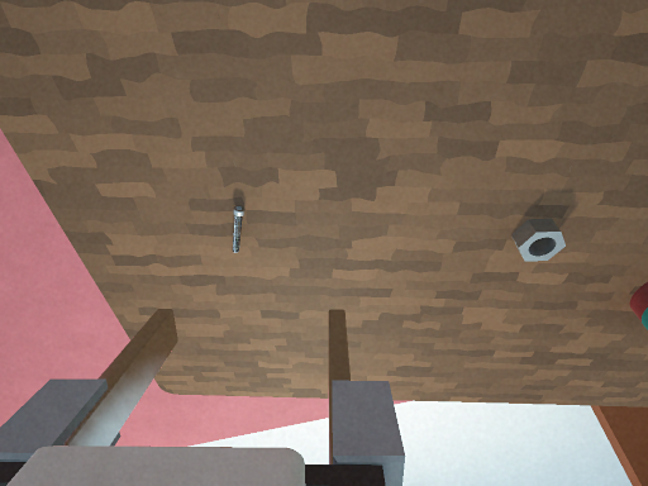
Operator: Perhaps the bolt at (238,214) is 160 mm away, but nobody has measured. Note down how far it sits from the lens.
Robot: 231 mm
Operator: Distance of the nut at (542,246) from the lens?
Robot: 245 mm
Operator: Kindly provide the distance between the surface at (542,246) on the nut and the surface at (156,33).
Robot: 259 mm
